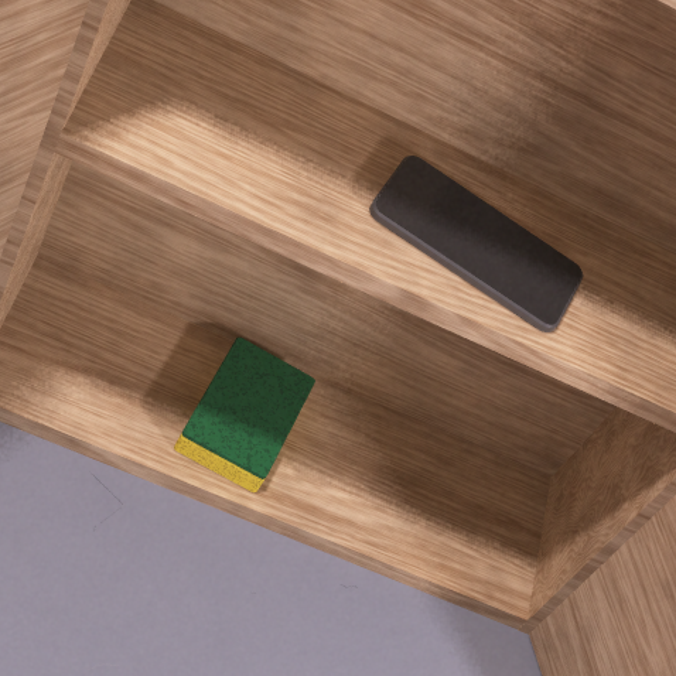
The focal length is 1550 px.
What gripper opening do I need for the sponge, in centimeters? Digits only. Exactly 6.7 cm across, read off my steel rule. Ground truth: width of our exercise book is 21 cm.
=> 6.7
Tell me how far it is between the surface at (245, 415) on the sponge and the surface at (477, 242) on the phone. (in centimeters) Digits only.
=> 26.5
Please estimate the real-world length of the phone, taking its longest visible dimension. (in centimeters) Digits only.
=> 13.8
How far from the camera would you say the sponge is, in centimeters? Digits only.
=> 114.2
